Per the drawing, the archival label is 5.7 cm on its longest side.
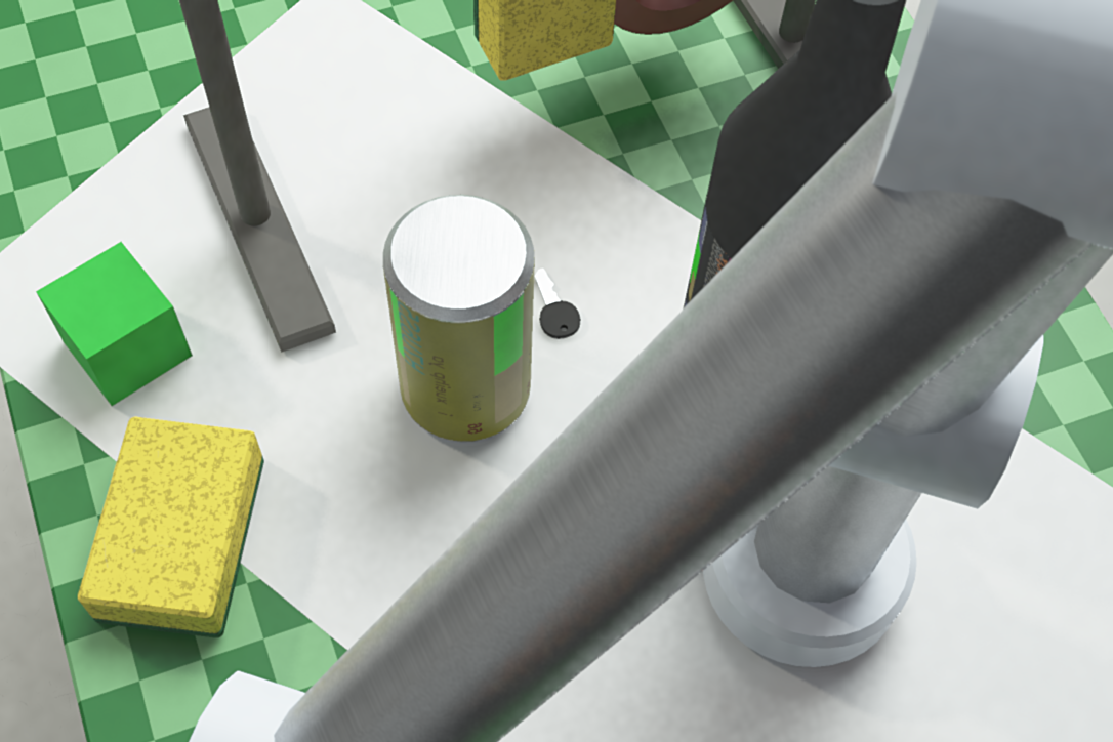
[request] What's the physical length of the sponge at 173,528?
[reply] about 9.8 cm
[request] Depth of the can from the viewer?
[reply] about 59.9 cm
